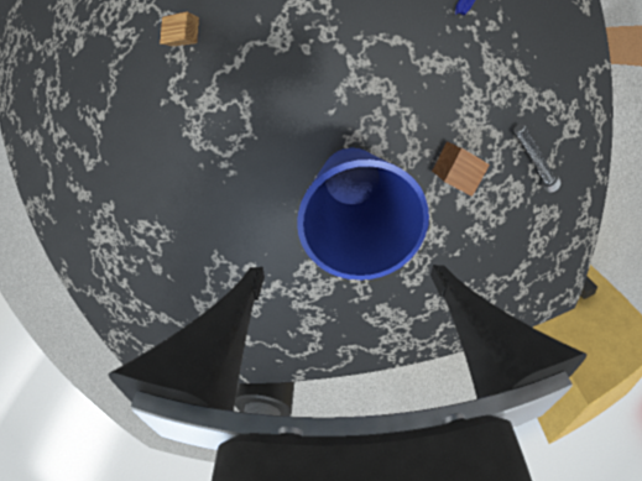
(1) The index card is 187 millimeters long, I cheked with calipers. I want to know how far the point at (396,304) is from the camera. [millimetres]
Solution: Maybe 280 millimeters.
